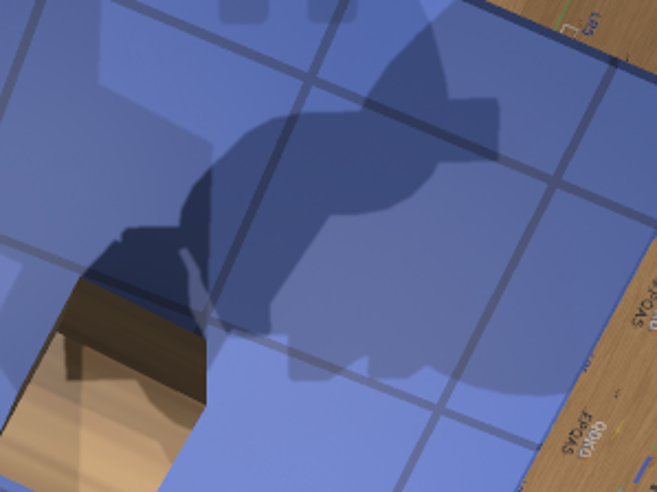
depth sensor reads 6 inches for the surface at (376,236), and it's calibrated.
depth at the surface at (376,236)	6 inches.
